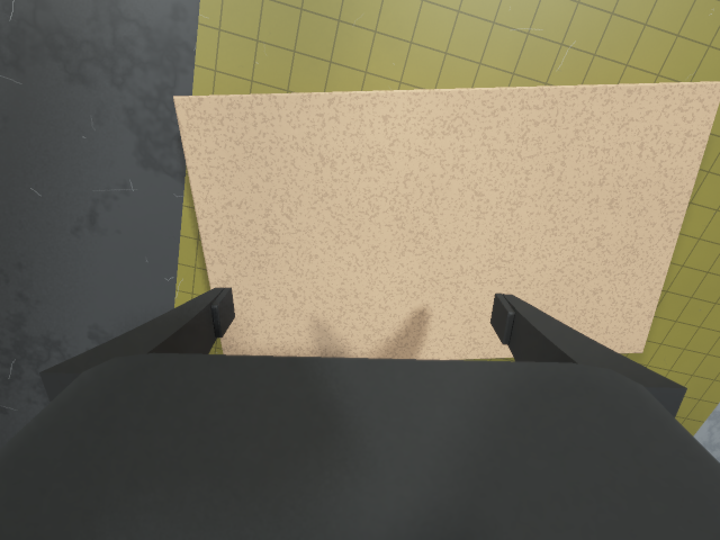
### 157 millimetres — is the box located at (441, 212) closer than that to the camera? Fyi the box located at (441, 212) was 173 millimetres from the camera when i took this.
No

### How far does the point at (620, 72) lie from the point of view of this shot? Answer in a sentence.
That's 181 millimetres.

